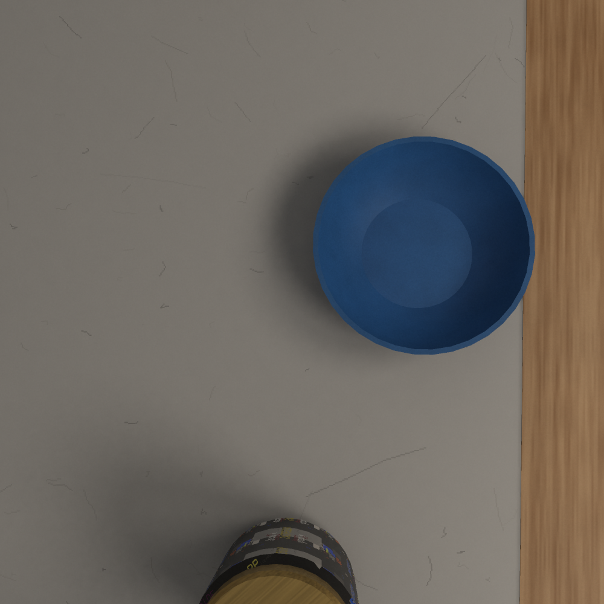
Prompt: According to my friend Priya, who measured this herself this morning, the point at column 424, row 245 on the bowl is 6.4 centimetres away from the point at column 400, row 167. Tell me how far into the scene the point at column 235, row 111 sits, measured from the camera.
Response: The camera is separated from the point at column 235, row 111 by 62.1 centimetres.

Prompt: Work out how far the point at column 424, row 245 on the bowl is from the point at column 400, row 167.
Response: In the real scene, the point at column 424, row 245 on the bowl and the point at column 400, row 167 are separated by 6.4 centimetres, point to point.

